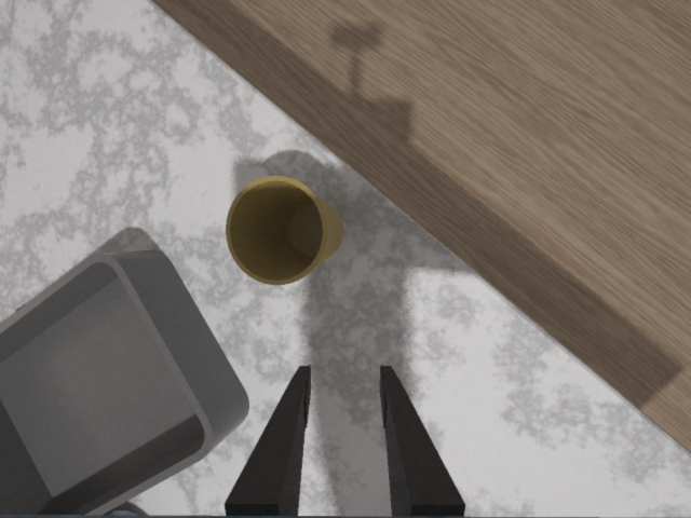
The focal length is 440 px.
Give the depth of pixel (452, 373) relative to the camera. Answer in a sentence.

Relative to the camera, pixel (452, 373) sits at a depth of 31.9 cm.

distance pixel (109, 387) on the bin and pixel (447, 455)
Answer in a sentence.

Between pixel (109, 387) on the bin and pixel (447, 455), the distance is 29.5 cm.

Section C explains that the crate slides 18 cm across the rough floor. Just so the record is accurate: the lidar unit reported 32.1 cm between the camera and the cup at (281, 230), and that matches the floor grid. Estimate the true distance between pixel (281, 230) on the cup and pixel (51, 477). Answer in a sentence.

The distance from pixel (281, 230) on the cup to pixel (51, 477) is 32.8 cm.

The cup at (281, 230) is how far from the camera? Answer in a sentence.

The camera sees the cup at (281, 230) at a depth of 32.1 cm.

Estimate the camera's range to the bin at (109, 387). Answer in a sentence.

Along the camera's viewing axis, the bin at (109, 387) is 38.2 cm out.

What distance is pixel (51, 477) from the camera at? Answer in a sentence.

Along the camera's viewing axis, pixel (51, 477) is 40.5 cm out.

